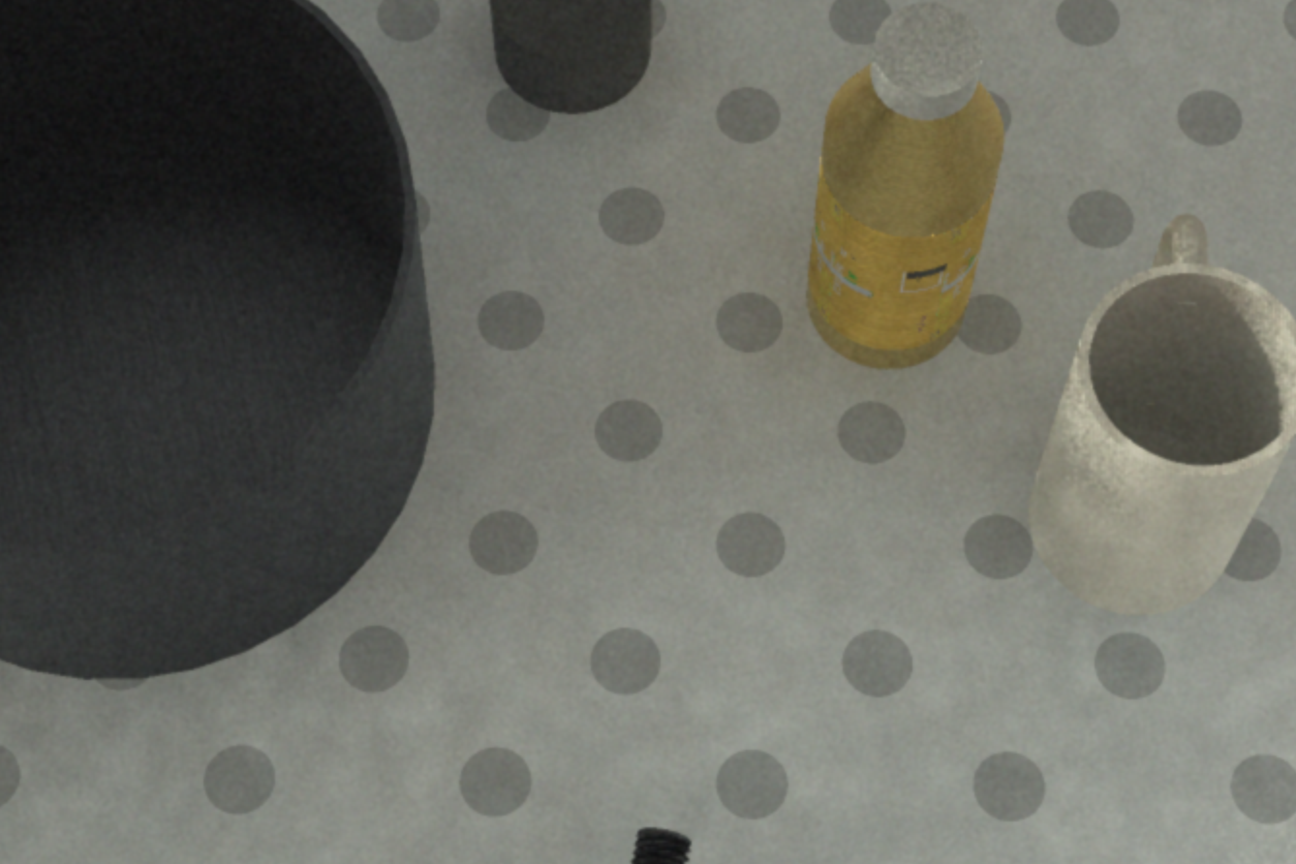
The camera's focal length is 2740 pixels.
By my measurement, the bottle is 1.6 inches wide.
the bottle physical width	1.6 inches
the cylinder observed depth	28.5 inches
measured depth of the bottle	24.8 inches
